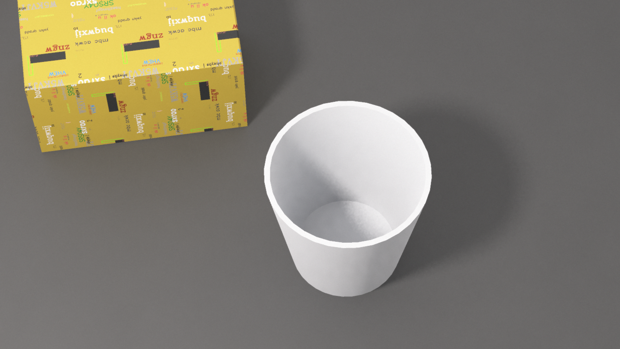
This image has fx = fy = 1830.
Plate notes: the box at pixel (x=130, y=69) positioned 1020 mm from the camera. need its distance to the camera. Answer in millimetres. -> 1020 mm
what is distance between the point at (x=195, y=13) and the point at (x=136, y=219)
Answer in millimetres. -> 124 mm
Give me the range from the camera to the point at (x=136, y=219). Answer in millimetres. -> 1056 mm
